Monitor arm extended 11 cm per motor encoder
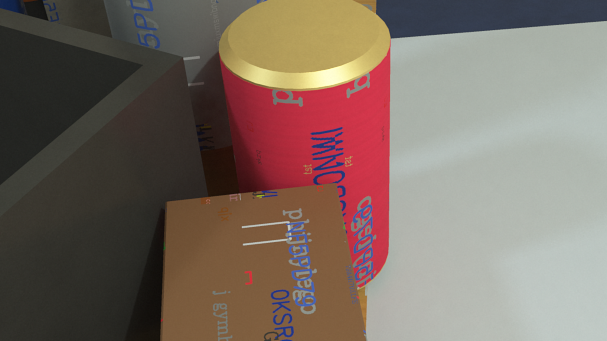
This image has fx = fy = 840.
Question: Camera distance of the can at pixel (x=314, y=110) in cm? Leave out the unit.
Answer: 30.5

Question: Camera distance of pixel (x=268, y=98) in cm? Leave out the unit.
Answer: 30.5

